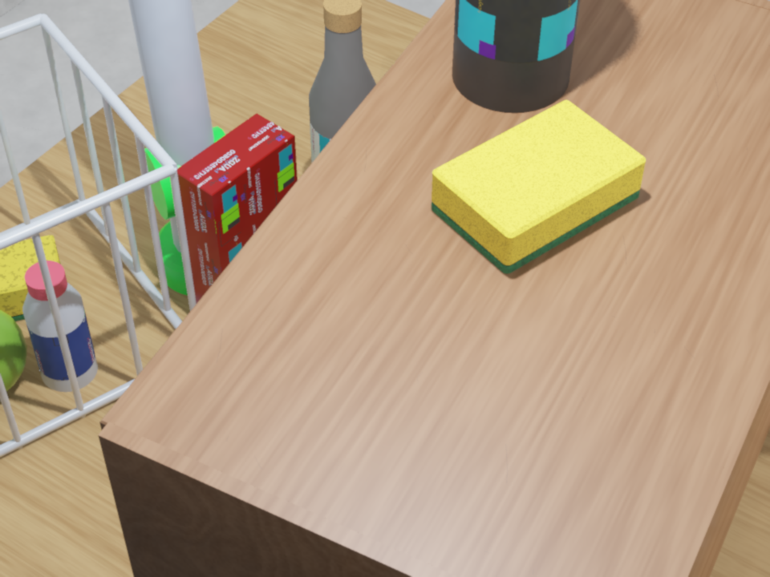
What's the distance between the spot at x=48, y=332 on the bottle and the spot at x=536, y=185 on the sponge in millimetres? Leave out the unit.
453
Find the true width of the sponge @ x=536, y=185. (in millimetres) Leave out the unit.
74
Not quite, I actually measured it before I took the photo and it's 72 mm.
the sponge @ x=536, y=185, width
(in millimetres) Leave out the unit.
72
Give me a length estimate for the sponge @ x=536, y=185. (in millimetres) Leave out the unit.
107
